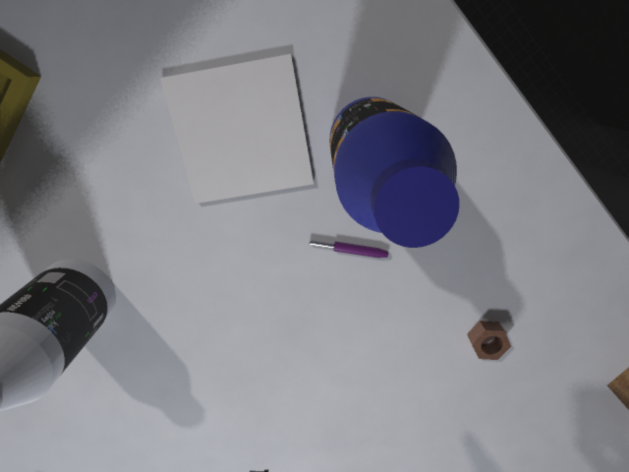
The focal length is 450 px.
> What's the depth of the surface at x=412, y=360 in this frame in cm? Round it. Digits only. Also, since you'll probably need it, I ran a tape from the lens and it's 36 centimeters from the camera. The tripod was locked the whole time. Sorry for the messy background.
36
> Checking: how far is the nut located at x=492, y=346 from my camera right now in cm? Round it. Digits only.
35
